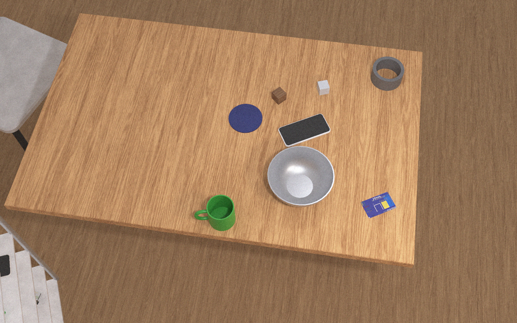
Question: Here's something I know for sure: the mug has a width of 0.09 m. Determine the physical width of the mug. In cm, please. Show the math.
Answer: Physical size = 9.0 cm (from the question)
No estimate is needed, so the answer is 9.0 cm.
